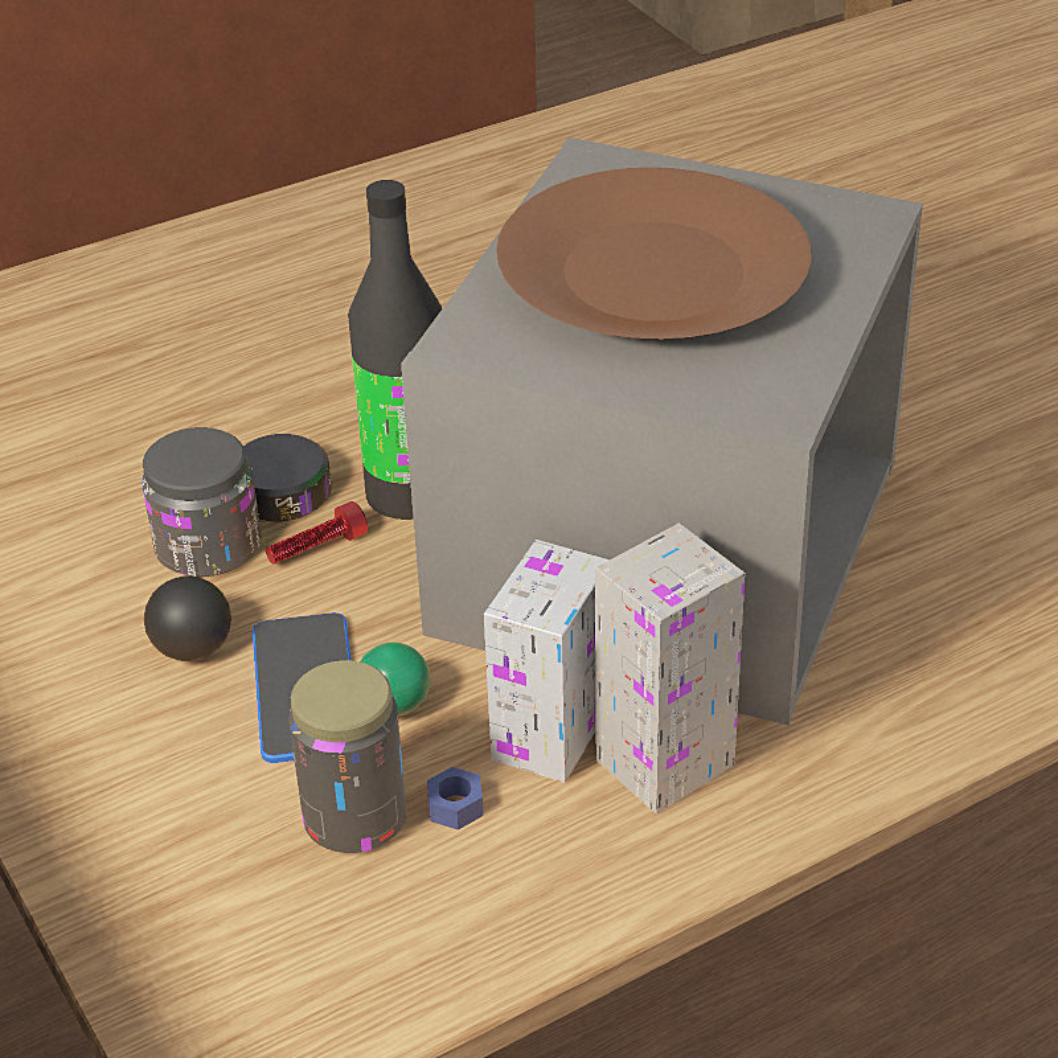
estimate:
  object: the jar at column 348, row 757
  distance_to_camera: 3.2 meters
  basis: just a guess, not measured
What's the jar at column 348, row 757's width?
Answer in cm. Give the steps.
Distance ≈ 145.5 cm
Opposite edges: (296, 763), (399, 749)
Size in pixels = √((399 - 296)² + (763 - 749)²) = 104 px
Focal length ≈ 2100 px
Real size = distance × size in pixels / focal length = 145.5 × 104 / 2100 = 7.2 cm
